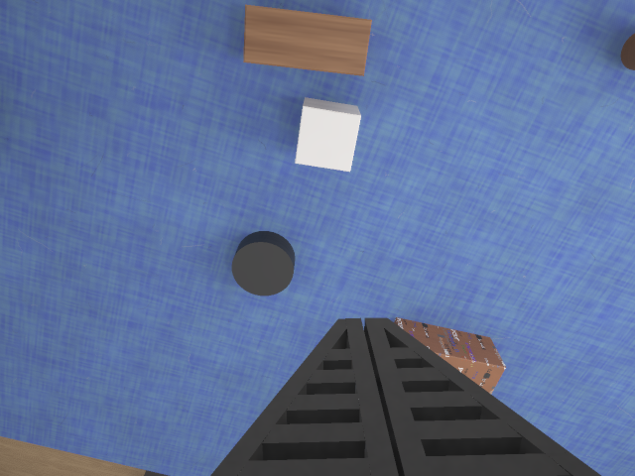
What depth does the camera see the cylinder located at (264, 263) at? 42.7 cm
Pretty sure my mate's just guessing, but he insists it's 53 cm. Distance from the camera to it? 42.7 cm
